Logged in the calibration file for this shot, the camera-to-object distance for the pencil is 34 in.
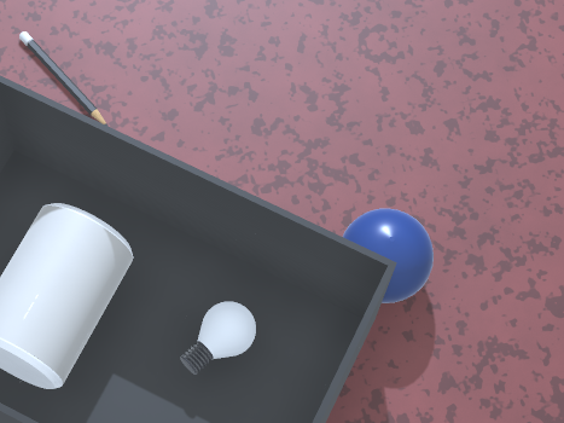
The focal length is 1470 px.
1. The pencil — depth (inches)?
34 in
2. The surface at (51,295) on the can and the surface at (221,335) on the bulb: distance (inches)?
3.7 in
